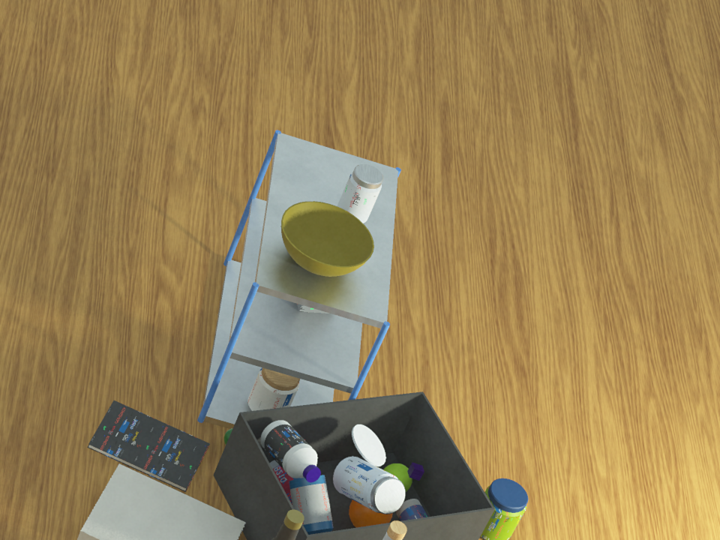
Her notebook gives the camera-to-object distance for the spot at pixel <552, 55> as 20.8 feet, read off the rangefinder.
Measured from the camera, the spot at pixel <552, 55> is 20.8 feet away.
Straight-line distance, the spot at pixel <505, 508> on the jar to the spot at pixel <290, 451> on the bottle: 1.7 feet.
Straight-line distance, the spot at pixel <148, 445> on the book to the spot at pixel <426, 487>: 2 feet.
